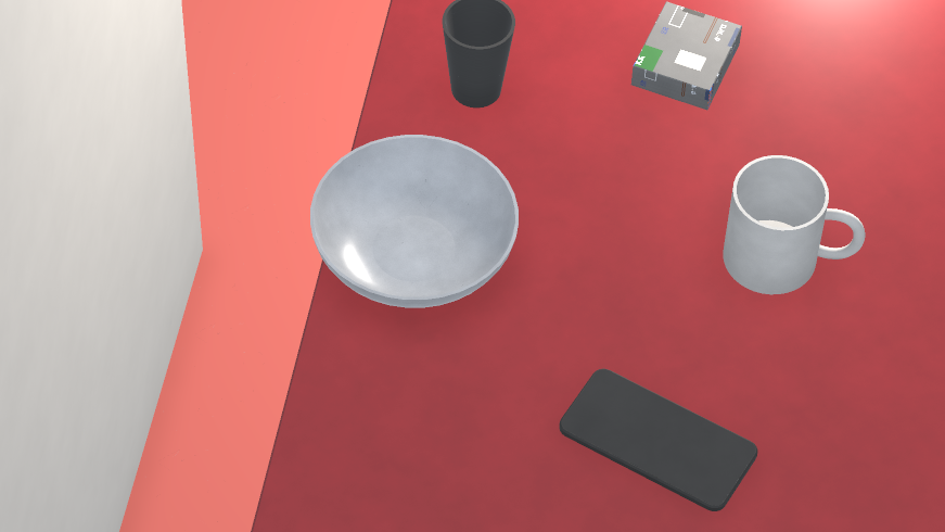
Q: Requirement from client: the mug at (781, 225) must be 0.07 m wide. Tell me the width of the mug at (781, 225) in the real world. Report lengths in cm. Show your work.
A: Depth ~ 247.0 cm
Endpoints: (728, 270), (826, 187)
Size in pixels = sqrt((826 - 728)**2 + (270 - 187)**2) = 128 px
Focal length ~ 2850 px
True size = depth * size in pixels / focal length = 247.0 * 128 / 2850 = 11.1 cm
